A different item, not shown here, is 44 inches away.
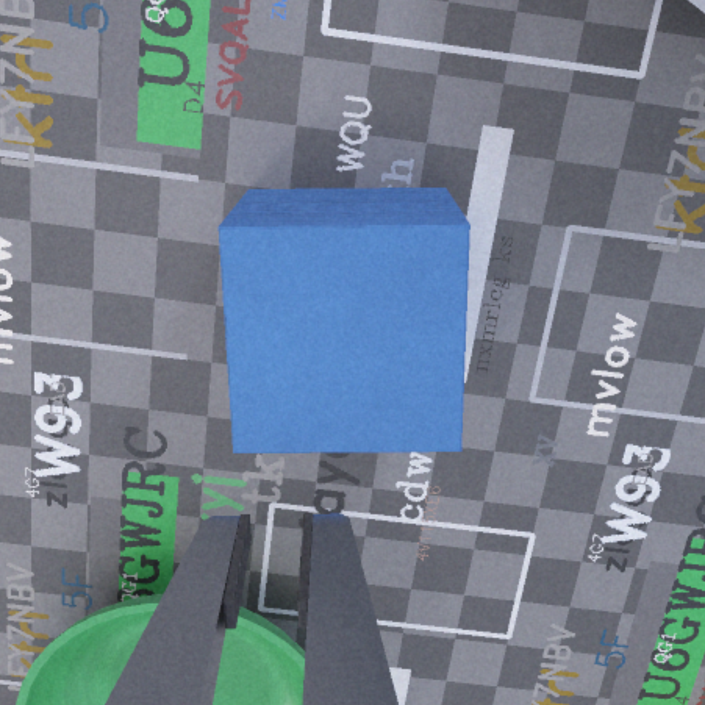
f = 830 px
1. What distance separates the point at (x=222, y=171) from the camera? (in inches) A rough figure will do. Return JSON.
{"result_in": 10}
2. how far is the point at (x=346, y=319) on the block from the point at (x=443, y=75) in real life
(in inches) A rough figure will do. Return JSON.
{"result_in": 3}
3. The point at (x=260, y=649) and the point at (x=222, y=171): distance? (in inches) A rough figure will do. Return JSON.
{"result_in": 7}
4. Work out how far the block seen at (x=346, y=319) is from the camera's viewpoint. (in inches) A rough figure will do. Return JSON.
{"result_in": 8}
